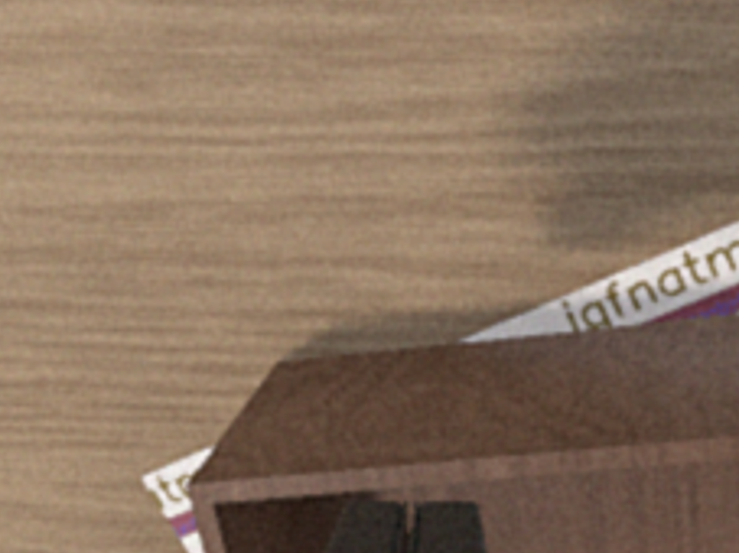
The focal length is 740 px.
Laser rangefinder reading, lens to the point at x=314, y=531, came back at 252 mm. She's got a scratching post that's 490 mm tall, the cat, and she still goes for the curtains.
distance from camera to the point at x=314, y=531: 252 mm
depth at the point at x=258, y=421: 208 mm
